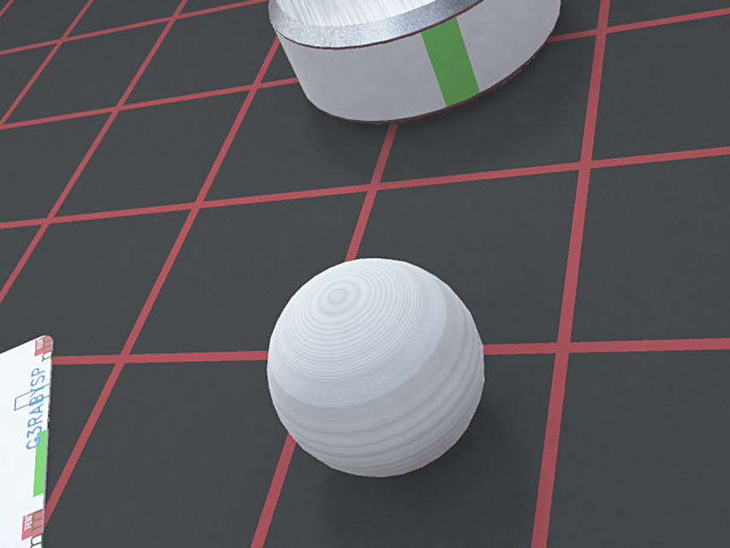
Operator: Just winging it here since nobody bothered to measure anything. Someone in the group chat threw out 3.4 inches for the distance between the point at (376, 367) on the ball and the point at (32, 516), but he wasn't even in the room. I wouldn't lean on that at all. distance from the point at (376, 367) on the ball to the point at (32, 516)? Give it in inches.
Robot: About 4.1 inches
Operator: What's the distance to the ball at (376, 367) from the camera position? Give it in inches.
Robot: About 6.5 inches
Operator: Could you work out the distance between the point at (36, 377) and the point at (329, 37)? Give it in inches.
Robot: About 4.8 inches
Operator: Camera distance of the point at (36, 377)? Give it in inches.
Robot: About 10 inches
